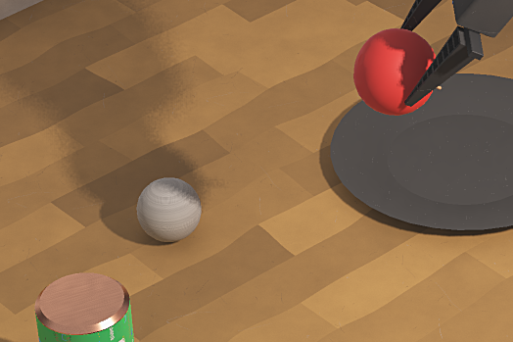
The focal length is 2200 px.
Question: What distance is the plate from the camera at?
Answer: ~203 centimetres

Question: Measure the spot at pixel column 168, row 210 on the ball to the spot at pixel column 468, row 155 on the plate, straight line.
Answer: ~30 centimetres

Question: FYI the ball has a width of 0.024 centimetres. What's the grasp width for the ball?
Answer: About 6 centimetres, going by the photo. Is 0.024 centimetres a typo?

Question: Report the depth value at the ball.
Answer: ~190 centimetres

